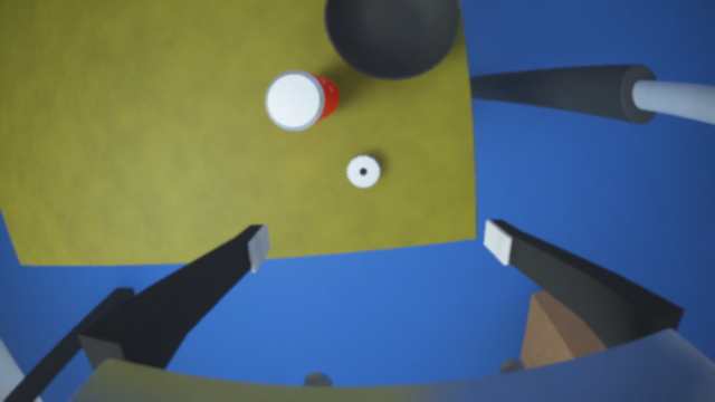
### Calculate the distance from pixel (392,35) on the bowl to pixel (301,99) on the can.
17.3cm

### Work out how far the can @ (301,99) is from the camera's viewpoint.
27.4cm

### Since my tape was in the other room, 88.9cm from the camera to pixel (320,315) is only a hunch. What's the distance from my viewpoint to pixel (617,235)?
138.2cm

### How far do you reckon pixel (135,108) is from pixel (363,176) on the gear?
35.2cm

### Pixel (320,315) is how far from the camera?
158.6cm

